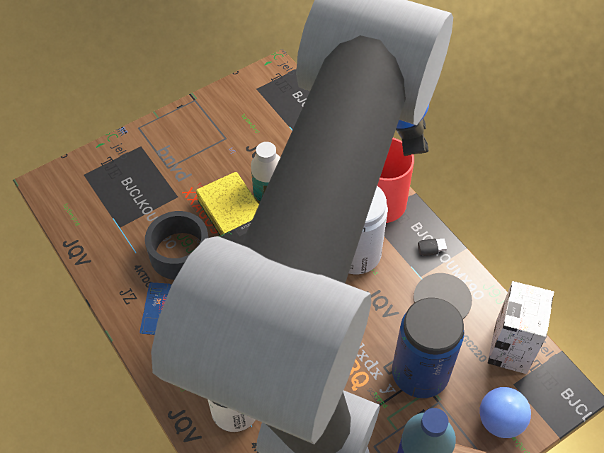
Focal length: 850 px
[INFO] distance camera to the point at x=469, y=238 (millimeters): 2414
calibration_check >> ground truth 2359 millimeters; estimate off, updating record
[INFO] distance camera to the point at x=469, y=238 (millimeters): 2359
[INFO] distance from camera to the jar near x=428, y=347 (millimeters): 1032
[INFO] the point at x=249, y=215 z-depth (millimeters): 1286
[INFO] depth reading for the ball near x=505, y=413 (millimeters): 1078
